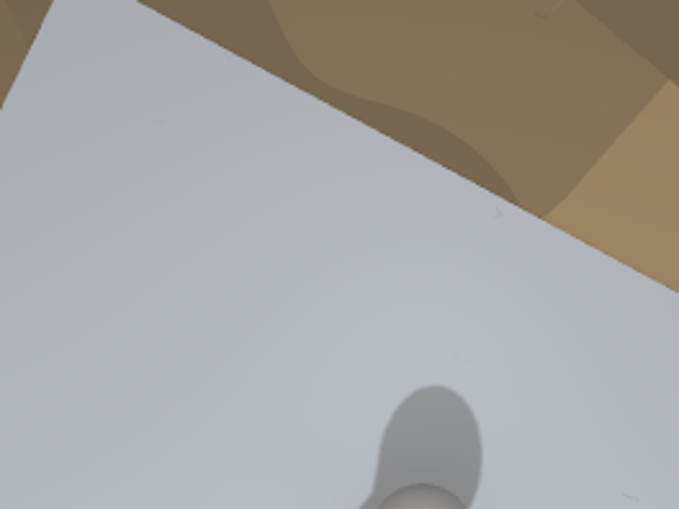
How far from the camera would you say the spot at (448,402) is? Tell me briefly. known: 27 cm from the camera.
Depth: 27 cm.
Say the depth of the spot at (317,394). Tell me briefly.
27.2 cm from the camera.
